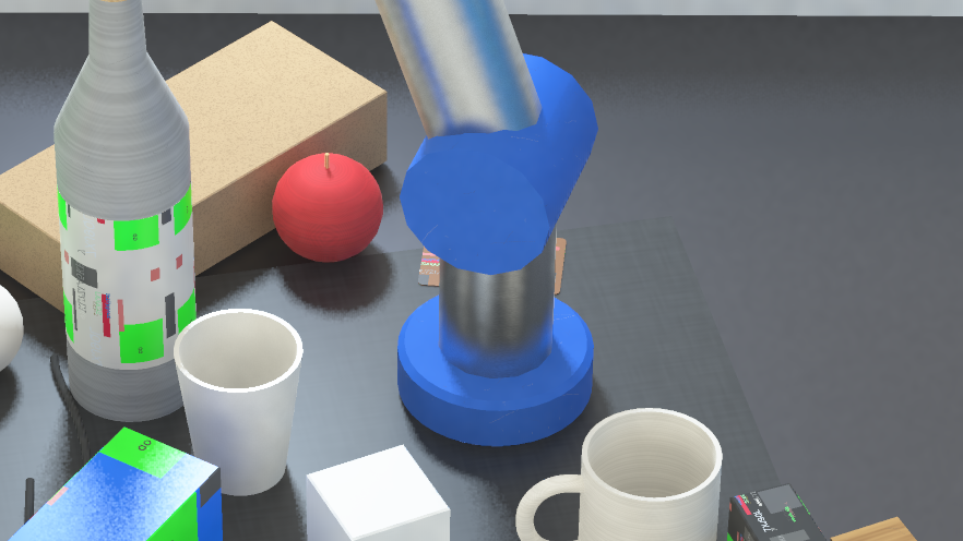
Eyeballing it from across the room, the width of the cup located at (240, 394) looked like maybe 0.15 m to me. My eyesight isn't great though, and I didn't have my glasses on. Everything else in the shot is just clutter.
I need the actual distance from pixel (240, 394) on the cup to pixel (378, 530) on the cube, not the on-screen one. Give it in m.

Close to 0.12 m.

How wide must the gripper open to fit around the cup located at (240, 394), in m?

0.06 m

